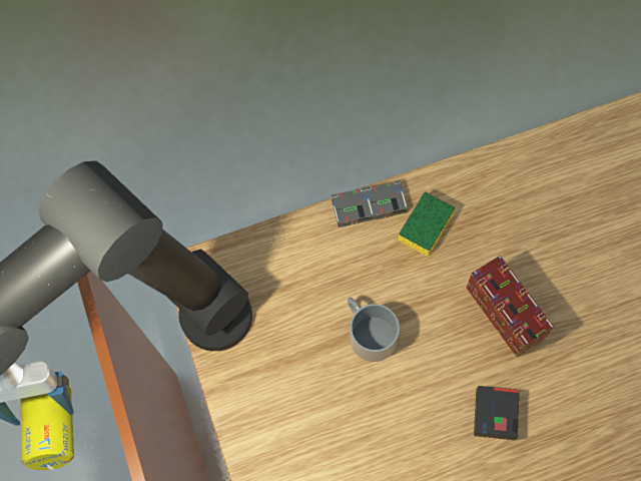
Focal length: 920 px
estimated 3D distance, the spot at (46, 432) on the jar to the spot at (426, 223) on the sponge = 0.78 m
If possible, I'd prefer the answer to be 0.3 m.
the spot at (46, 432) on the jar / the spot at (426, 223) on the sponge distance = 0.78 m
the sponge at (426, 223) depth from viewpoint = 1.75 m
